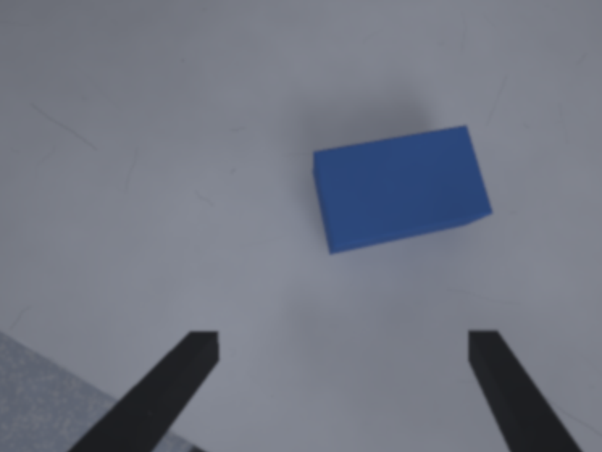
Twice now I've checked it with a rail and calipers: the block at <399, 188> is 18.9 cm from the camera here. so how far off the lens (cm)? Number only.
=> 18.9
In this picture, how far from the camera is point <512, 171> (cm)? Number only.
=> 22.8
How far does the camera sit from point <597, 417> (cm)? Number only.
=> 20.7
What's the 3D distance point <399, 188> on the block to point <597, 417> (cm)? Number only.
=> 16.4
